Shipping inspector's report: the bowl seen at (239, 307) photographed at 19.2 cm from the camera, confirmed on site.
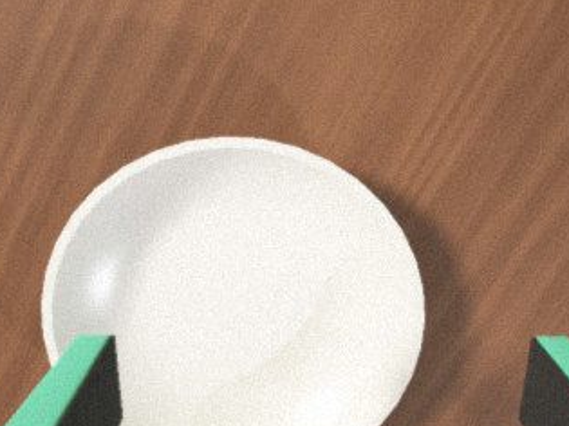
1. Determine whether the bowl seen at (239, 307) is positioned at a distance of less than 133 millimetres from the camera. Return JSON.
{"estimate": false}
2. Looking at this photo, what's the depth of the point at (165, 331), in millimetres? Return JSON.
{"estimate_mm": 194}
